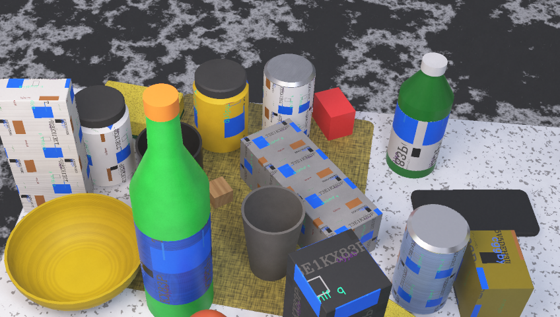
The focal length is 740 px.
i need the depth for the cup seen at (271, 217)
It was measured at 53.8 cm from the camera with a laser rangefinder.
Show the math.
Depth = 53.8 cm (as stated)
Answer: 53.8 cm
